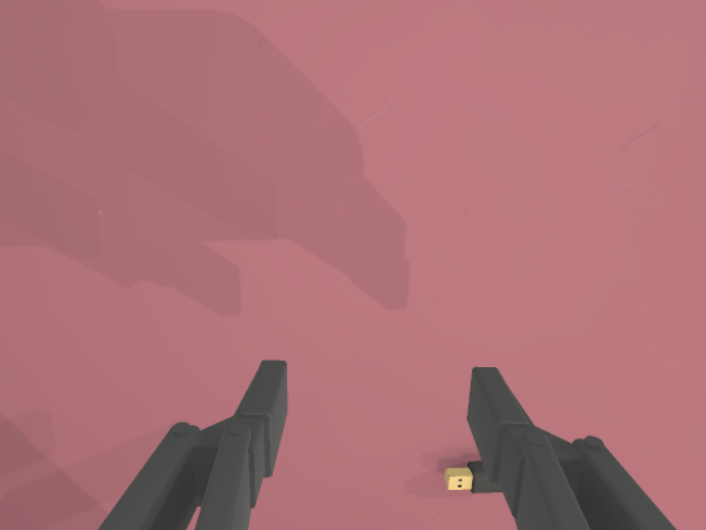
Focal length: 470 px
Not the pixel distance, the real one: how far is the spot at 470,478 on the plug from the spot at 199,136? Approx. 20.4 centimetres
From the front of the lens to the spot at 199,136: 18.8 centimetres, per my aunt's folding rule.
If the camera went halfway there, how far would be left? 9.4 centimetres
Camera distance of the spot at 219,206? Approx. 19.7 centimetres
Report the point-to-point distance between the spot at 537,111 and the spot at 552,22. Approx. 3.4 centimetres
